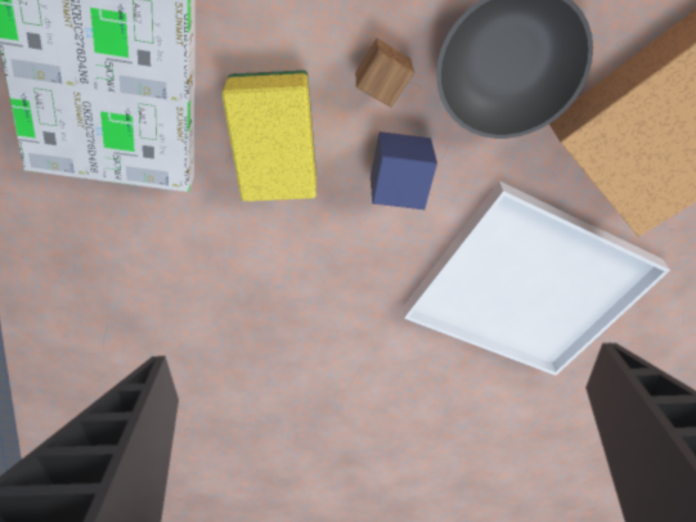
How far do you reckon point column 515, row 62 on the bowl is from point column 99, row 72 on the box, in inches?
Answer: About 10.8 inches
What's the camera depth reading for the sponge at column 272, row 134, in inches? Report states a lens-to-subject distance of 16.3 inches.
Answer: 16.3 inches
